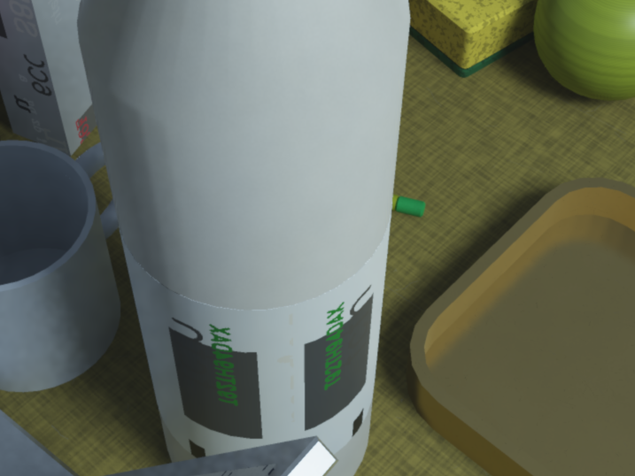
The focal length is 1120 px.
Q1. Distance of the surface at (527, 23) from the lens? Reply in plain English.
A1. It's 61.1 cm away.

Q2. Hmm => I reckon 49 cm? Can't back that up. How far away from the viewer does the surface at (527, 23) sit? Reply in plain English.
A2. 61.1 cm or so.

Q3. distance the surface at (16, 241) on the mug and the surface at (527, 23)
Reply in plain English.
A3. roughly 29.5 cm

